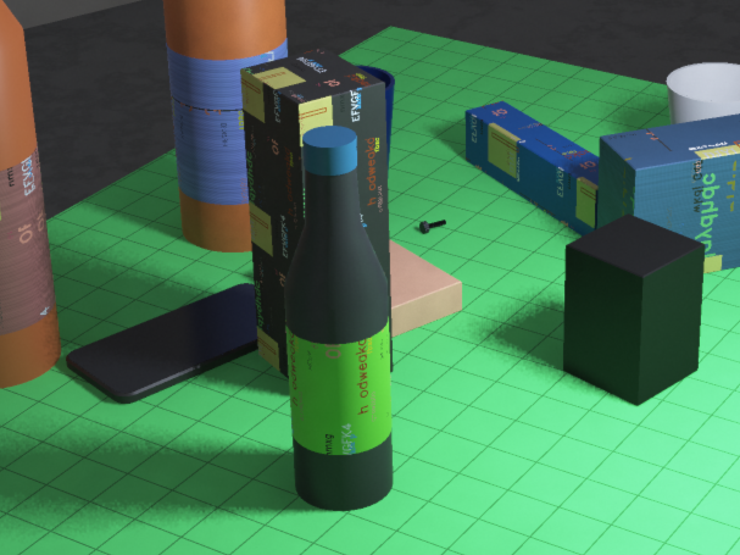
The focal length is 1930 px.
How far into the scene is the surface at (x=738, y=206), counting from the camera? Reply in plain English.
1.384 metres from the camera.
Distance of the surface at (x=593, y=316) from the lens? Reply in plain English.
1.247 metres, roughly.
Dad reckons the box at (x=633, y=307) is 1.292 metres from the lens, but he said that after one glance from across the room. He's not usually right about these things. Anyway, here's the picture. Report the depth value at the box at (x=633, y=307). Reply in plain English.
Roughly 1.216 metres from the viewpoint.
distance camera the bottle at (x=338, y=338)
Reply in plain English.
The bottle at (x=338, y=338) sits about 1.098 metres away.
